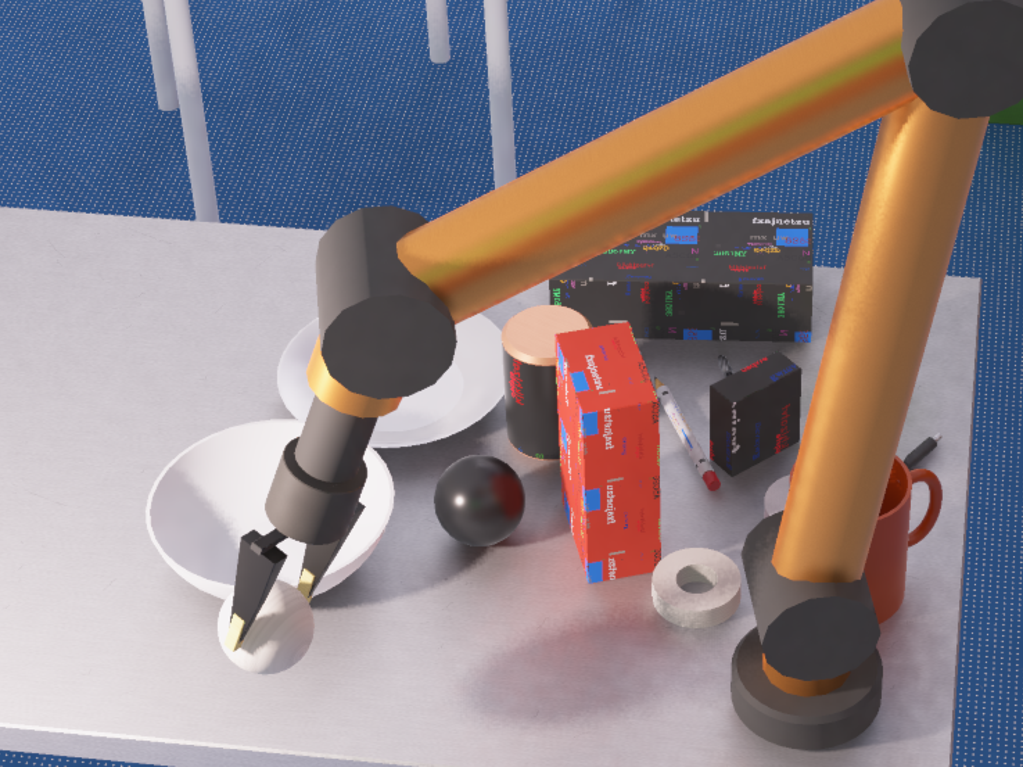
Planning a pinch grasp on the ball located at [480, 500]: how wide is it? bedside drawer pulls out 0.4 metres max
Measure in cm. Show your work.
Depth ~ 210.1 cm
Edges: (434, 500), (524, 500)
Apparent size = 524 - 434 = 90 px
Focal length ~ 2720 px
True size = depth * apparent size / focal length = 210.1 * 90 / 2720 = 7.0 cm
